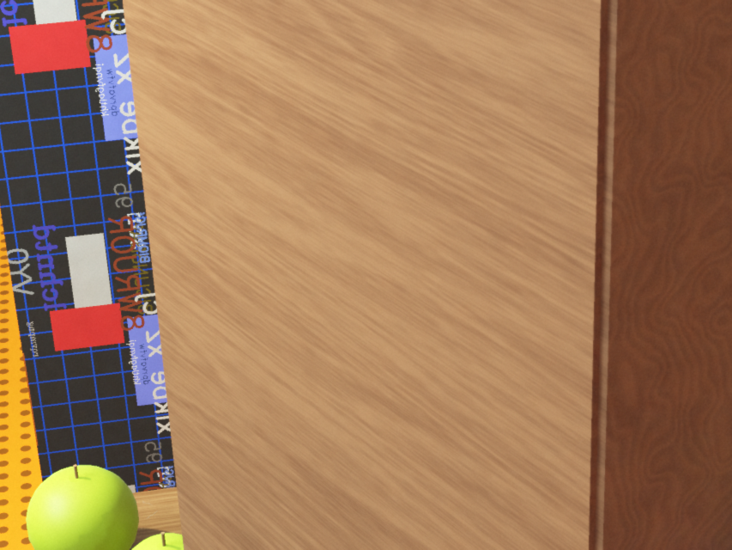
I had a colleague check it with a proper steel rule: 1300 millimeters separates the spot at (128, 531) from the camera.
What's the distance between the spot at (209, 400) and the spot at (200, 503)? Roughly 93 millimeters.
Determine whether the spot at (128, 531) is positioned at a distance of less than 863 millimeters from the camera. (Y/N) N.
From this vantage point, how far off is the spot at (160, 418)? Roughly 1686 millimeters.
